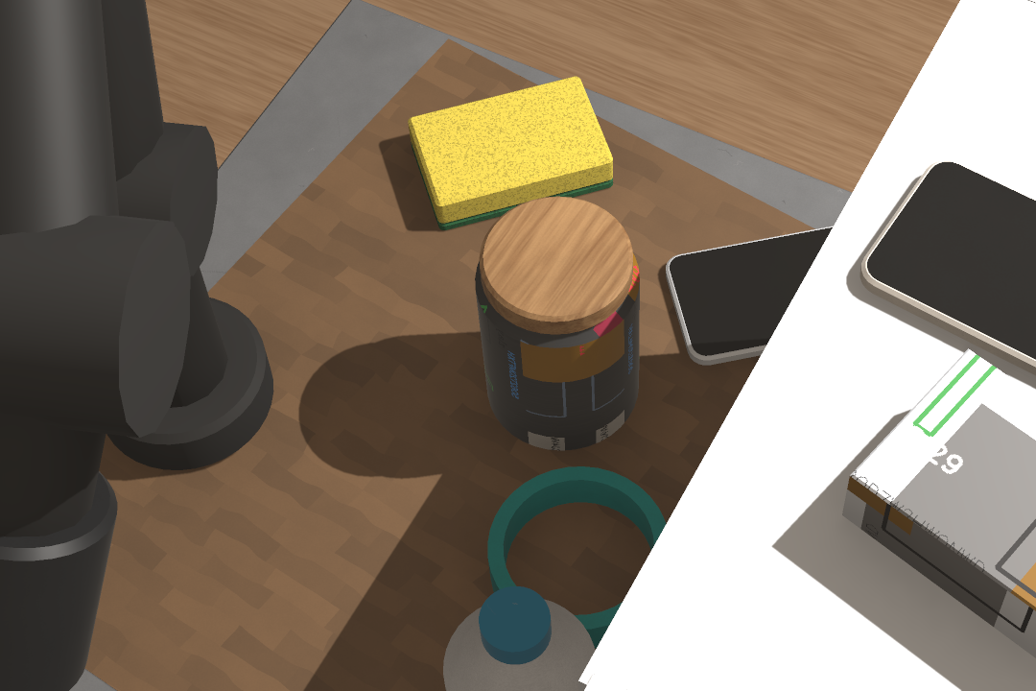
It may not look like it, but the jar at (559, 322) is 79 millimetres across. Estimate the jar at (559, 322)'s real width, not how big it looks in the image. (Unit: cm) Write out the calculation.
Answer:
True span = 7.9 cm (from the question)
There's nothing to calculate: the width is 7.9 cm.
